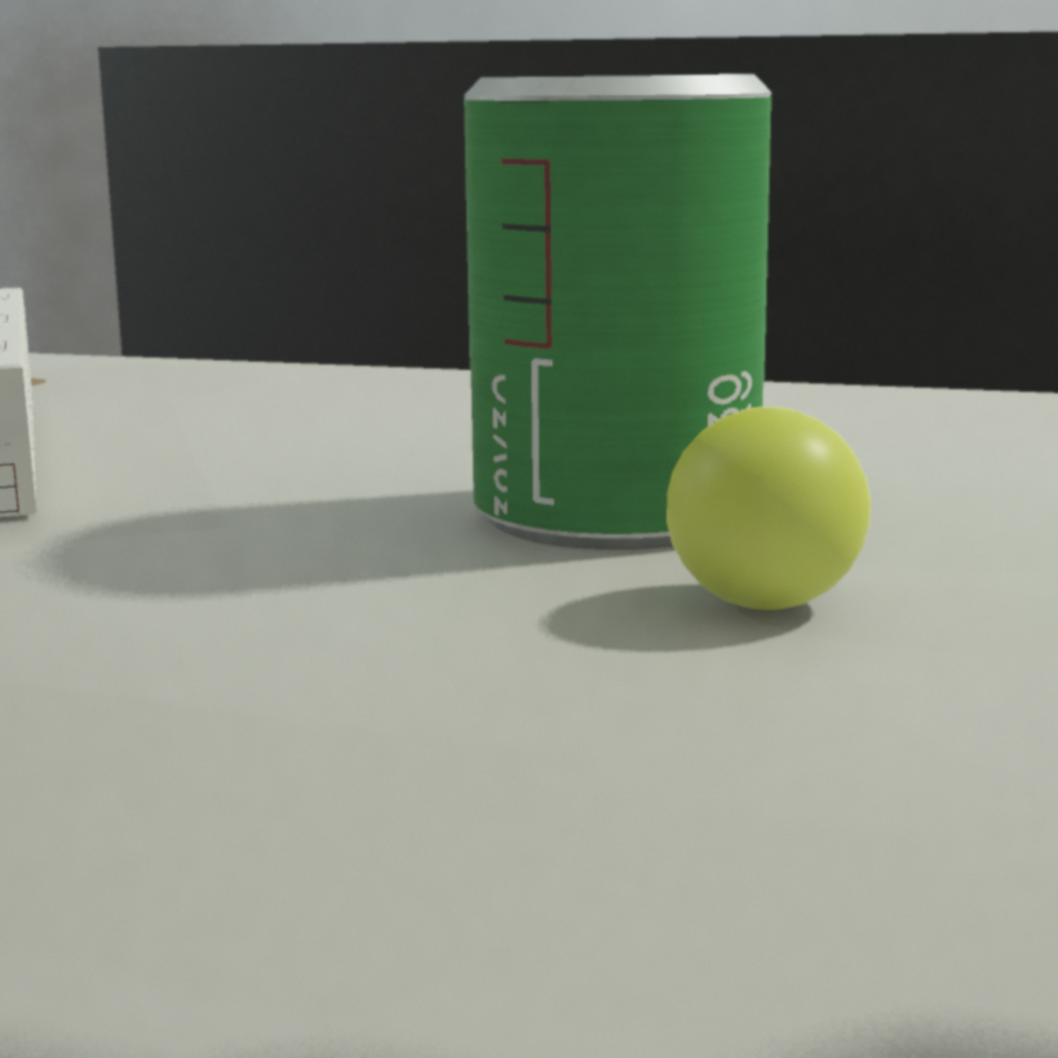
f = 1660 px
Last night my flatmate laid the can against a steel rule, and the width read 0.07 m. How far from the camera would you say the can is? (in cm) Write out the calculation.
Real size: about 7.0 cm, as given
Edges: (470, 312), (765, 312)
Size in the image = 765 - 470 = 295 px
Depth = focal length * real size / size in the image = 1660 * 7.0 / 295 = 39.4 cm
